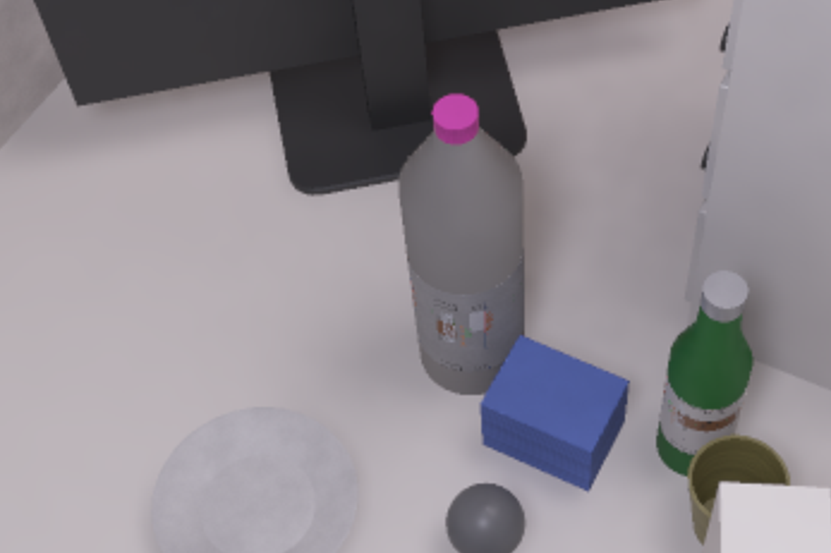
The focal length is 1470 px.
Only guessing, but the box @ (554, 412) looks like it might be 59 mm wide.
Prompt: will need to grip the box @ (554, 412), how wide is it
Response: approximately 103 mm

